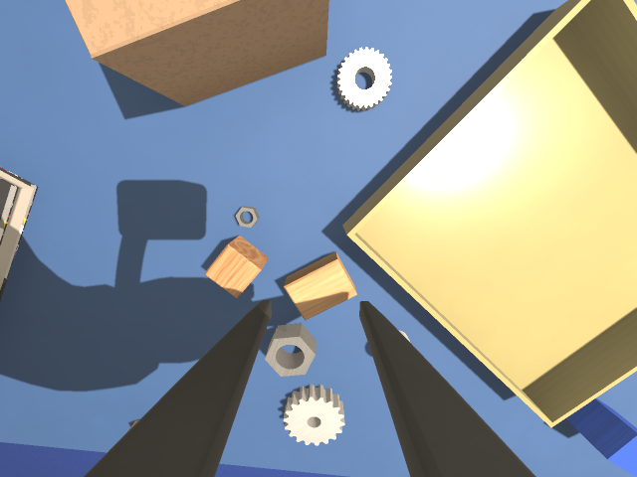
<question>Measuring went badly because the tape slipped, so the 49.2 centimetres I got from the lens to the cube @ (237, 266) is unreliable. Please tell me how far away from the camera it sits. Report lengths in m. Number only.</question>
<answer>0.158</answer>
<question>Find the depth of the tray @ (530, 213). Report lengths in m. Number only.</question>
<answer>0.171</answer>
